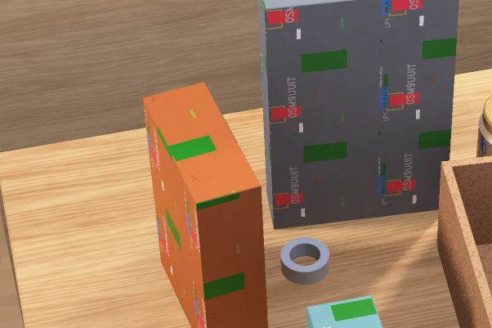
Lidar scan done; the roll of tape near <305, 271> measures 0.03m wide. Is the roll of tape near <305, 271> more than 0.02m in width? Yes
